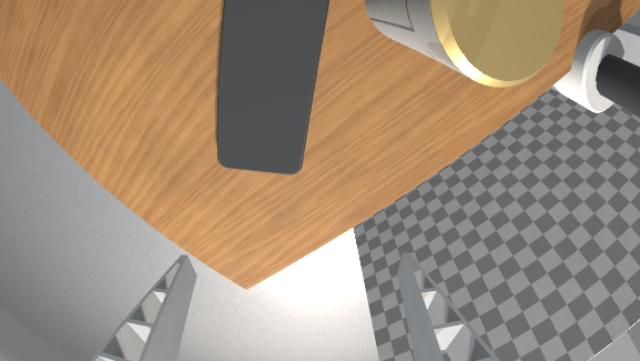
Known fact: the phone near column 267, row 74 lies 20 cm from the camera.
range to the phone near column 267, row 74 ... 20 cm.
